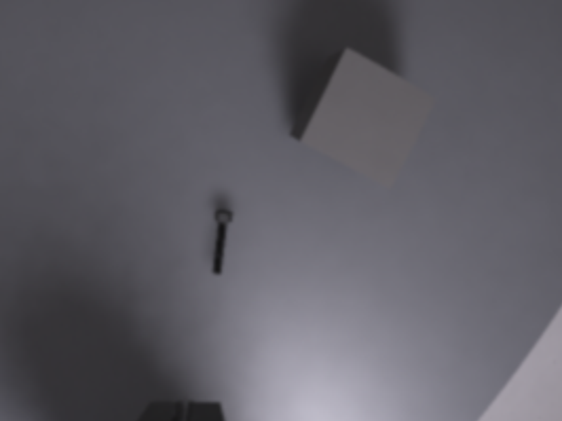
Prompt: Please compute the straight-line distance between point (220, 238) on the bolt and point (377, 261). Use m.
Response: 0.066 metres

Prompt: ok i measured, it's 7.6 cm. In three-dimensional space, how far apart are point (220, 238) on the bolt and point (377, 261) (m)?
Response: 0.076 metres

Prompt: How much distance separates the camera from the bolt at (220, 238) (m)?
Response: 0.223 metres

